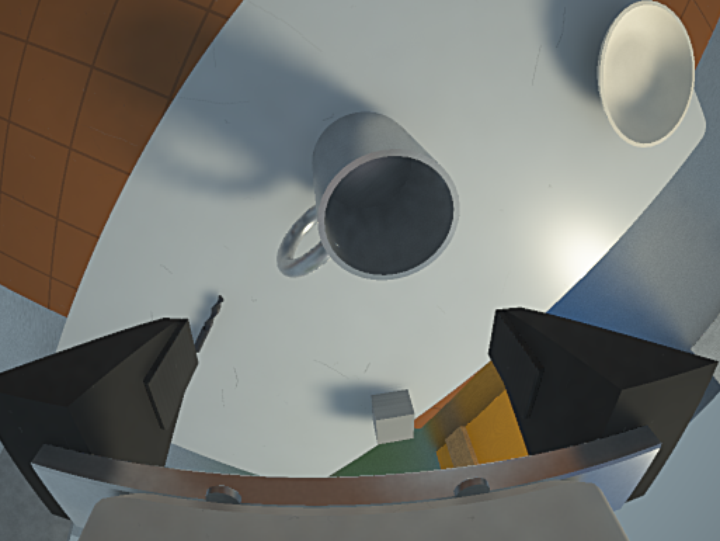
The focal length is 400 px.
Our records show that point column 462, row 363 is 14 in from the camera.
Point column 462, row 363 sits 14 in from the camera.
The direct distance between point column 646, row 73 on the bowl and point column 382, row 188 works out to 9 in.
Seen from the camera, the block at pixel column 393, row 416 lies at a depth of 13 in.
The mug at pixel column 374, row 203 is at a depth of 10 in.
